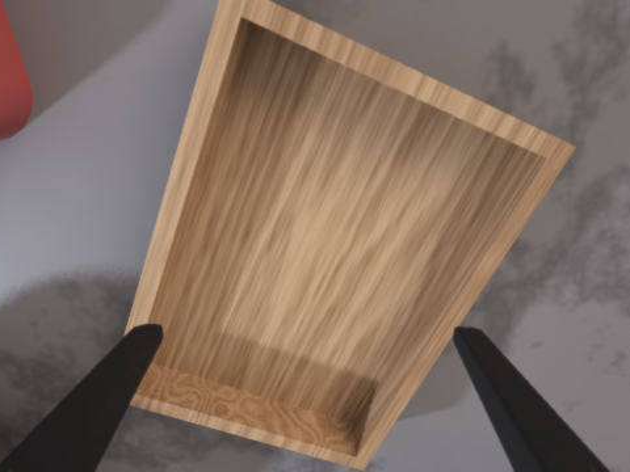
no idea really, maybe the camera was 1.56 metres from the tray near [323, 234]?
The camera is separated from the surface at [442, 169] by 0.15 metres.
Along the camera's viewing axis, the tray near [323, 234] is 0.16 metres out.
